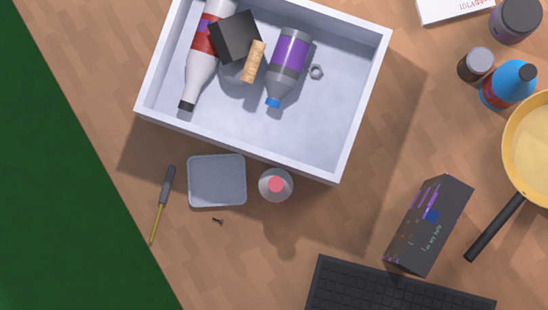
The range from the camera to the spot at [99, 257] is 10.6 feet.
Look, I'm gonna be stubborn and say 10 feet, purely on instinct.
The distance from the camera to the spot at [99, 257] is 10.6 feet.
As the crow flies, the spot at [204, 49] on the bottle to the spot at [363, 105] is 1.1 feet.
